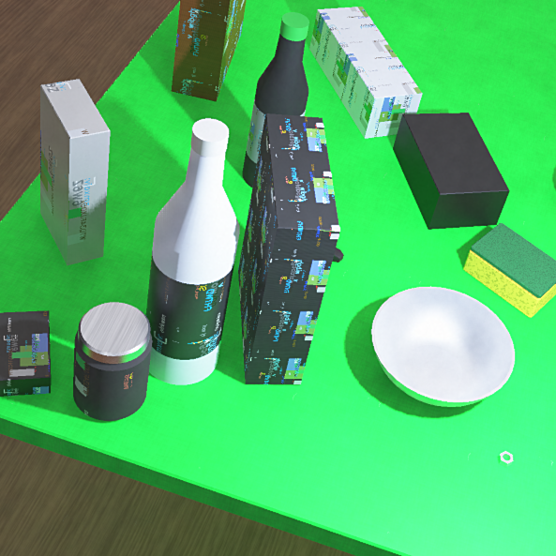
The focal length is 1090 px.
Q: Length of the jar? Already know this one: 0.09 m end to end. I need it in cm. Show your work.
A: True size ≈ 9.0 cm (your figure)
No estimate is needed, so the answer is 9.0 cm.
